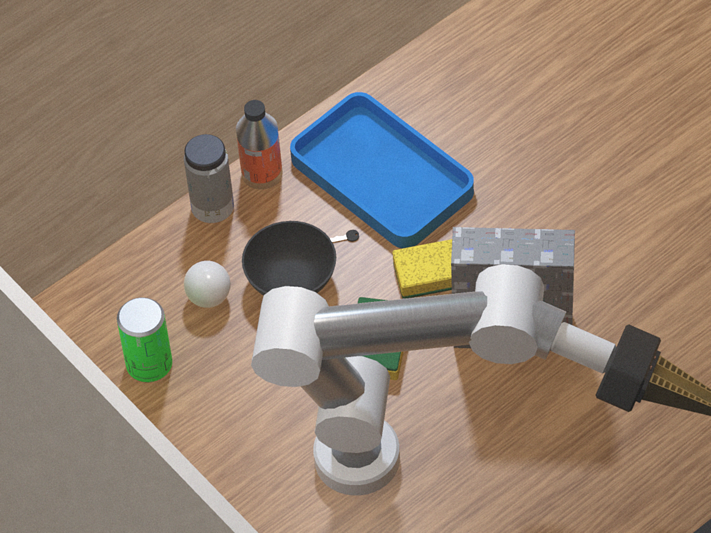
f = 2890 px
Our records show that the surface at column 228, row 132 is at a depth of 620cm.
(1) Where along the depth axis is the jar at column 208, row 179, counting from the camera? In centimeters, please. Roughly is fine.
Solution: 464cm.
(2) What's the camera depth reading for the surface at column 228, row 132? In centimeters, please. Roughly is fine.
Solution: 620cm.
